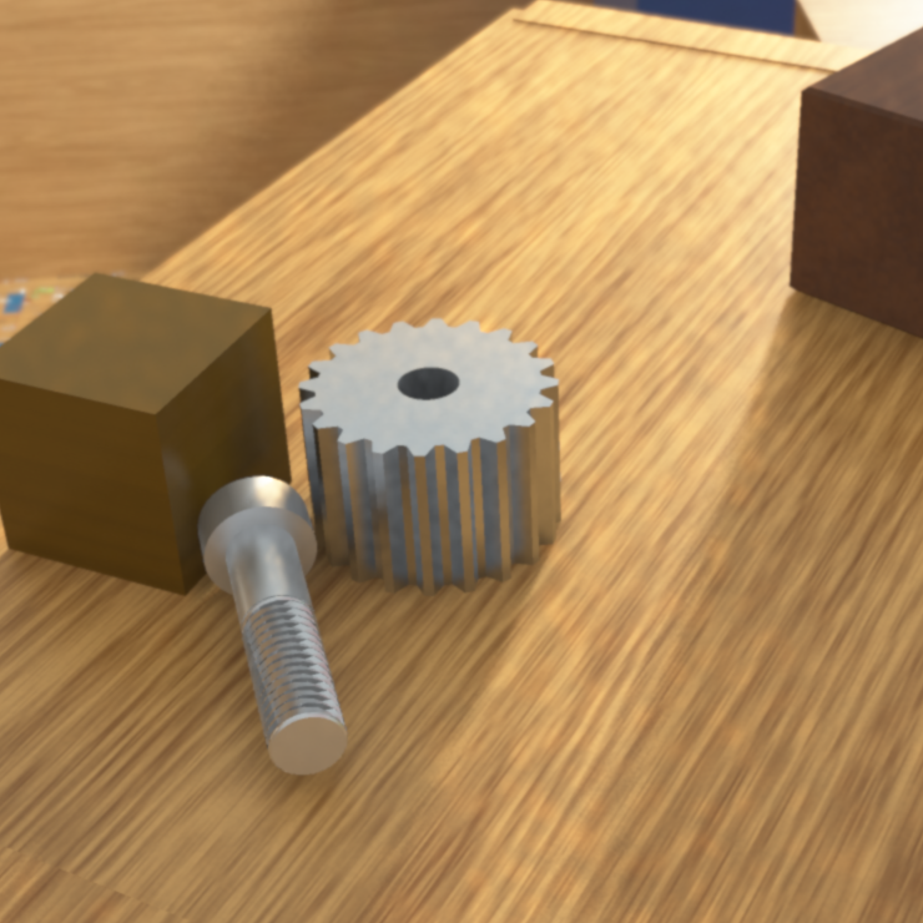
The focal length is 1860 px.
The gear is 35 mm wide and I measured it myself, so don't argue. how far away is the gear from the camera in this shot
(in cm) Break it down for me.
Real size = 3.5 cm, as given
Edge pixels: (307, 467), (559, 448)
Size in pixels = √((559 - 307)² + (467 - 448)²) = 253 px
Depth = focal length · real size / size in pixels = 1860 · 3.5 / 253 = 25.7 cm
